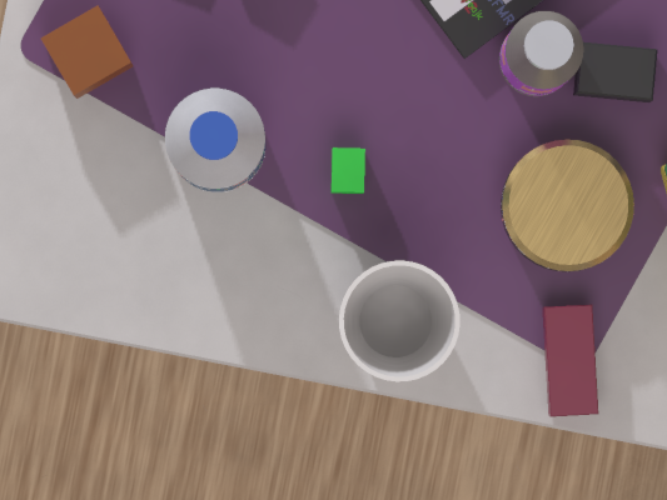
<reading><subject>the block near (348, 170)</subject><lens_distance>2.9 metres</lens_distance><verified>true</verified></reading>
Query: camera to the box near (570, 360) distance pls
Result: 2.91 metres.
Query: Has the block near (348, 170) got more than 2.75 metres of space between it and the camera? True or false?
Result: True.
